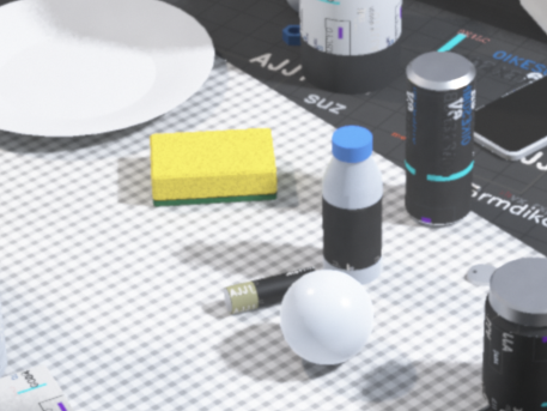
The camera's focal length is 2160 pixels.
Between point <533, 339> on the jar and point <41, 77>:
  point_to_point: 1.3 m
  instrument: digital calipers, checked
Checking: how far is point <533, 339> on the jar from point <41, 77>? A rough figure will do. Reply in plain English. You said it's 1.3 m.
